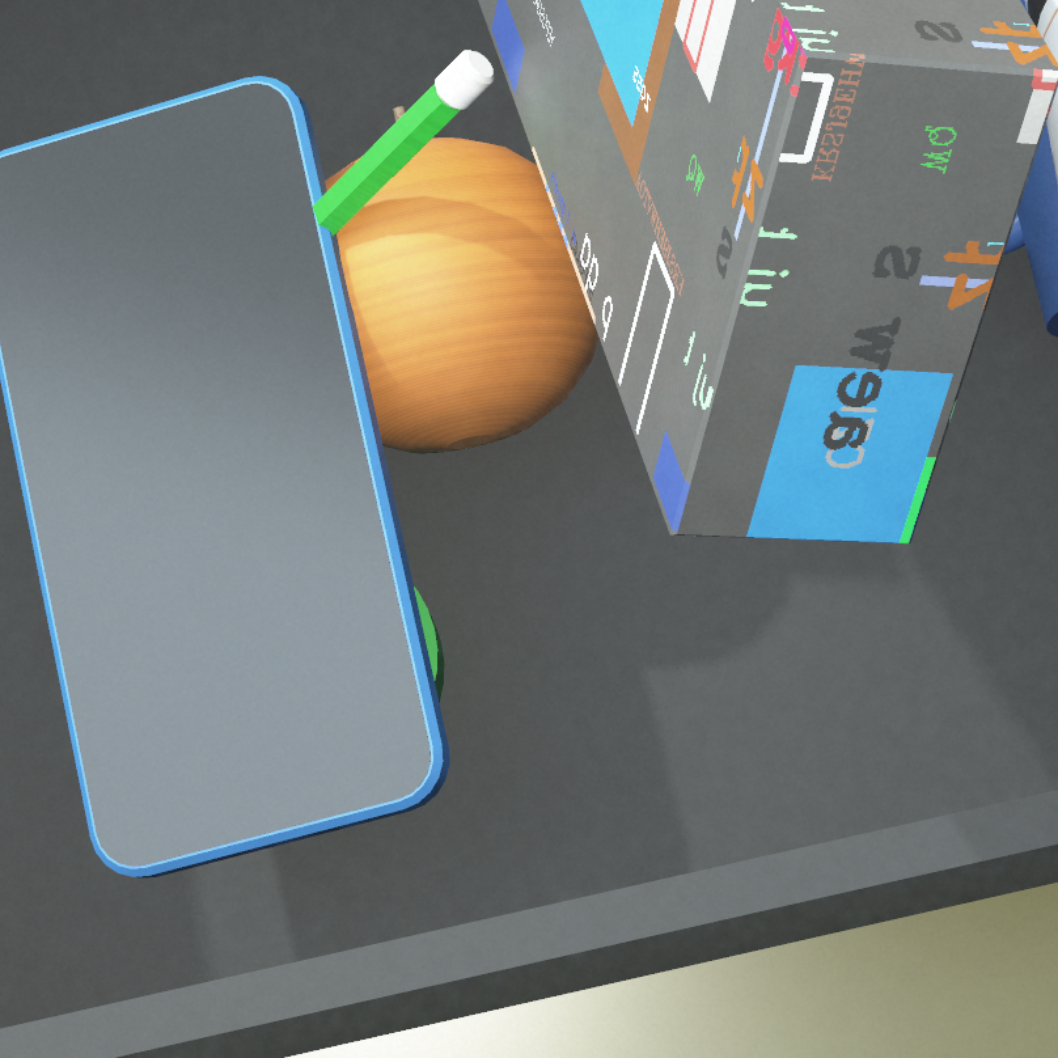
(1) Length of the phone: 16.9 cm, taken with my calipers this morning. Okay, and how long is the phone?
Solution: It's 16.9 cm, as stated.
